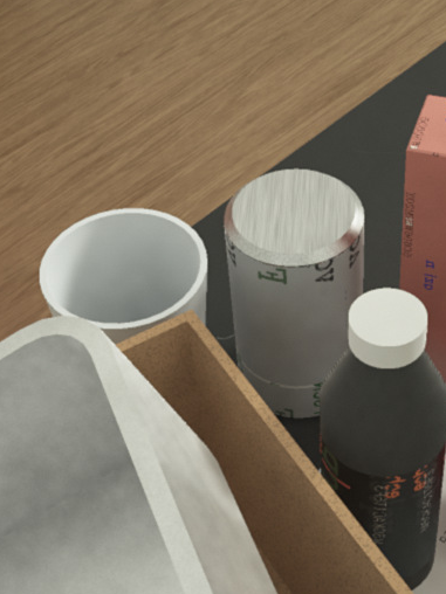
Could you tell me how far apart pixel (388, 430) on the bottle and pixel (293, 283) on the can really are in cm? Pixel (388, 430) on the bottle and pixel (293, 283) on the can are 10.9 cm apart.
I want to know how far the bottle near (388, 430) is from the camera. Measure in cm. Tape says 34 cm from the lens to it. The camera sees the bottle near (388, 430) at a depth of 34 cm.
